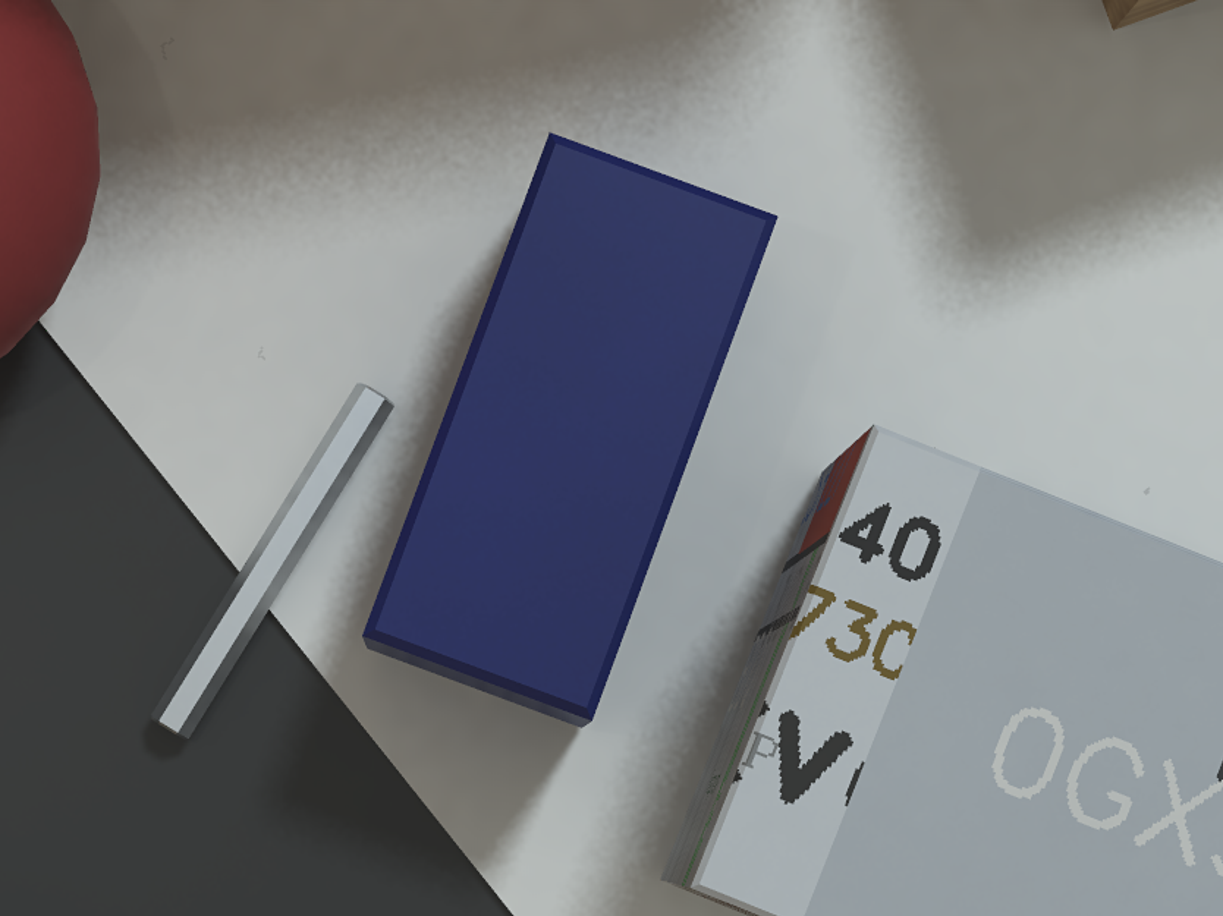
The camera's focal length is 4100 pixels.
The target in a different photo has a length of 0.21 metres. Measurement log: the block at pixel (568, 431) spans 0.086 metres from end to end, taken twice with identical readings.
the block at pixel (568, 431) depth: 0.644 metres.
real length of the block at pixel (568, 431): 0.086 metres.
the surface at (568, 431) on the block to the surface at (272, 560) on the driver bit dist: 0.067 metres.
